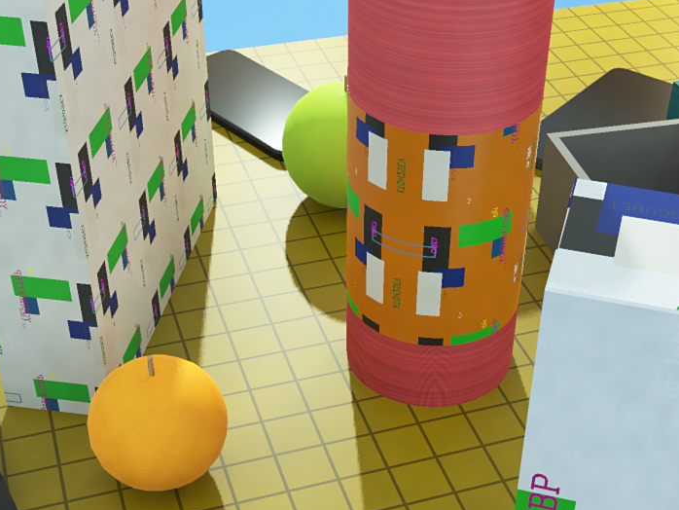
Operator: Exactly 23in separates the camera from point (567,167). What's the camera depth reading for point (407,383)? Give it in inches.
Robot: roughly 20.3in
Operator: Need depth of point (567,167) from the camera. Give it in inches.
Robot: 23in
